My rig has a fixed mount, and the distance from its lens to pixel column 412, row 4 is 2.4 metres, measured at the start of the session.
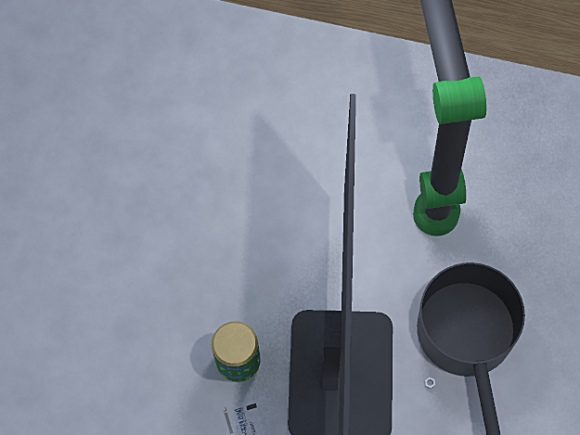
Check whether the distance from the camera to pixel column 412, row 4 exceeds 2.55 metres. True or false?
false

